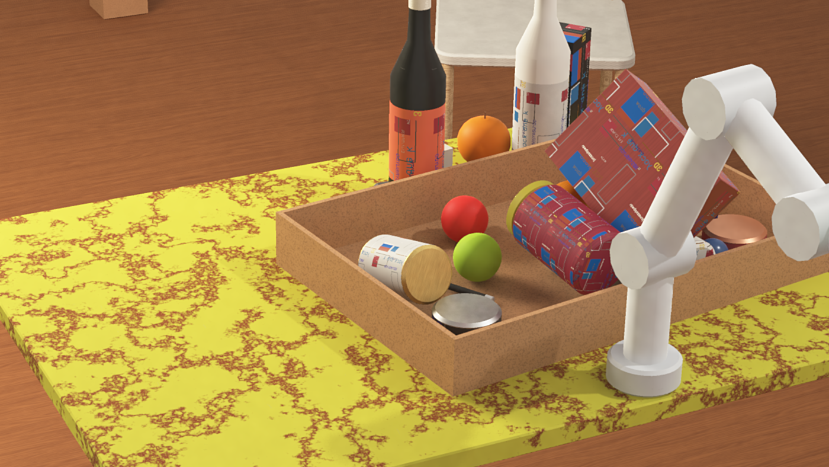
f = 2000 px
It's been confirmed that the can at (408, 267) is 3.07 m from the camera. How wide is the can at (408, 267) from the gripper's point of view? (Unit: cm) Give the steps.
Distance = 307.0 cm (your figure)
Opposite edges: (399, 294), (411, 240)
Span in the image = sqrt((411 - 399)^2 + (294 - 240)^2) = 55 px
Actual span = distance * span in the image / focal length = 307.0 * 55 / 2000 = 8.4 cm
